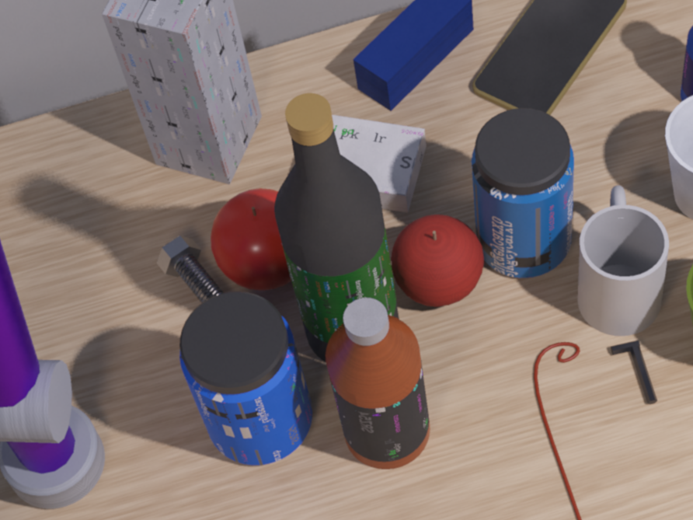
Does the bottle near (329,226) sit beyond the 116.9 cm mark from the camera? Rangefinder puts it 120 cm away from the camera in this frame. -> yes
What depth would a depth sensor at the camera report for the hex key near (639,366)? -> 134.7 cm
